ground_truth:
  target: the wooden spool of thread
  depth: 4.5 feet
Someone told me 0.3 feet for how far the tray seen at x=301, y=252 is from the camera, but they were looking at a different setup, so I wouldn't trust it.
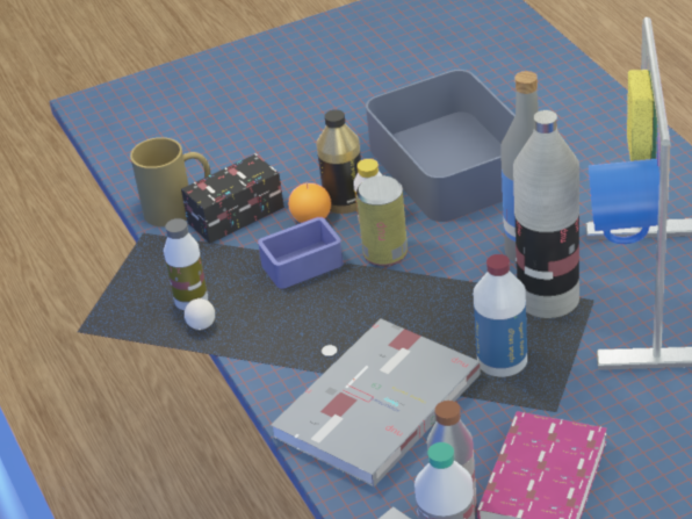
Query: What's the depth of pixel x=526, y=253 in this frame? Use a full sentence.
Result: Relative to the camera, pixel x=526, y=253 sits at a depth of 7.4 feet.
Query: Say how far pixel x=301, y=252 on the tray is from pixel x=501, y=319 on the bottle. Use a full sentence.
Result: As the crow flies, pixel x=301, y=252 on the tray to pixel x=501, y=319 on the bottle is 1.4 feet.
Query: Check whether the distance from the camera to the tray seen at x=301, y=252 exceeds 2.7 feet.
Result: Yes.
